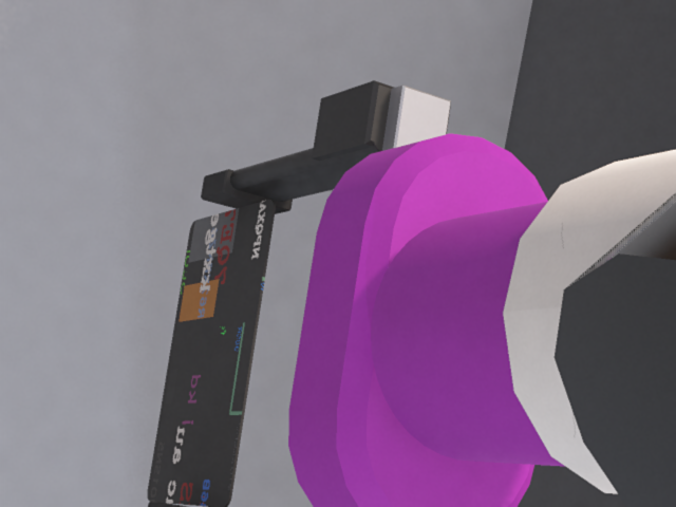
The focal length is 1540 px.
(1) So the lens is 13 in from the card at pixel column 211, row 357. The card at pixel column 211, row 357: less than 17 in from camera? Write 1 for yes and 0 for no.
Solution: 1
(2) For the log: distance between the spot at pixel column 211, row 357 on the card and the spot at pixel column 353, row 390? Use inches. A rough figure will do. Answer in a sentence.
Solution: It comes to 4 in.
